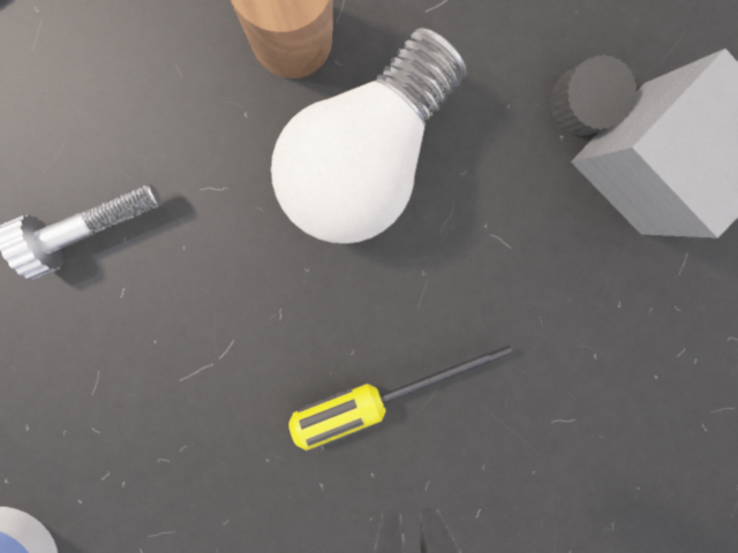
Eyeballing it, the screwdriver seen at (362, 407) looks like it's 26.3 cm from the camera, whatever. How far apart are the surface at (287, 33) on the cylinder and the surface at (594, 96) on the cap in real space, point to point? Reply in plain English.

12.6 cm

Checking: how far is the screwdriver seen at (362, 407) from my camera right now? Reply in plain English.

Looks like 21.8 cm.

